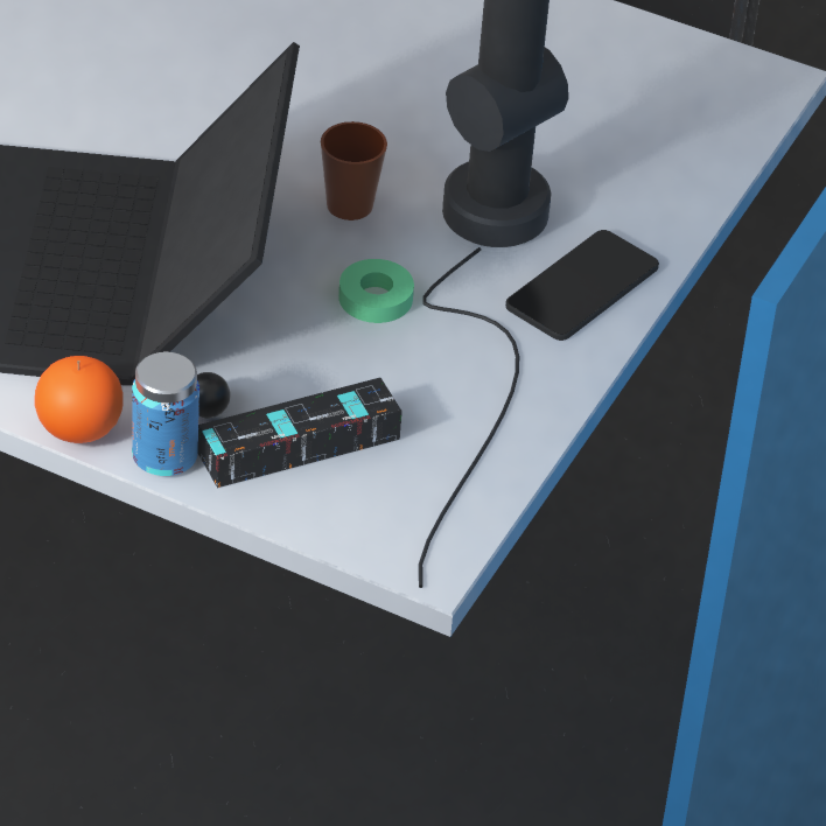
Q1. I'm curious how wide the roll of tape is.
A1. Around 7 cm.

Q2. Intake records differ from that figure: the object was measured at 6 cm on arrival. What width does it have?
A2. 6 cm.

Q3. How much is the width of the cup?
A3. Around 5 cm.

